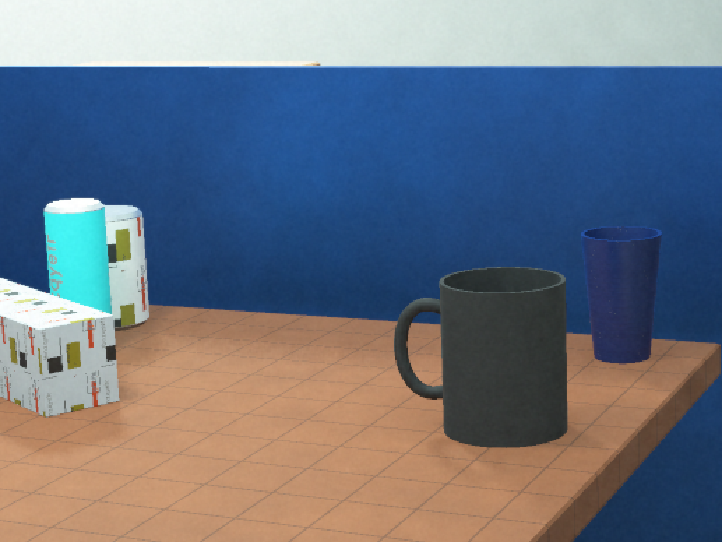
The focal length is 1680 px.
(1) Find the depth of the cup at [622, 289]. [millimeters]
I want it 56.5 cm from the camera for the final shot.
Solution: ~1384 mm
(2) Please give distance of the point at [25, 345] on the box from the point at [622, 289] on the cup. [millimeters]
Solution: ~484 mm
